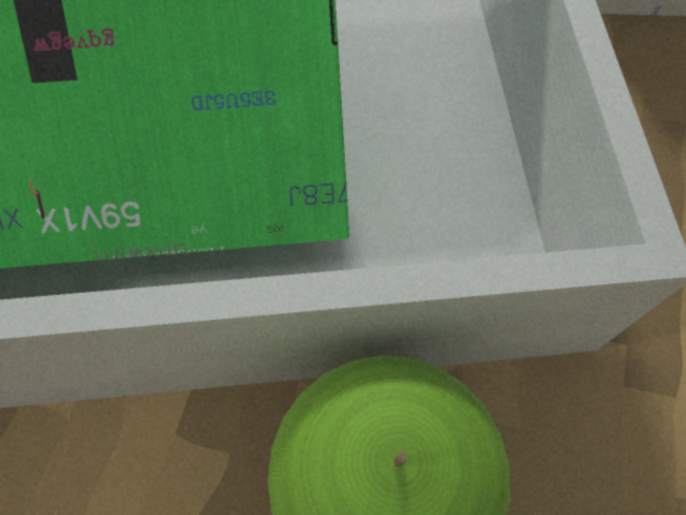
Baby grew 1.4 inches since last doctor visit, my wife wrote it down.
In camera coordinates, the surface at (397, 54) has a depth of 12.1 inches.
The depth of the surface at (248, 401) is 9.4 inches.
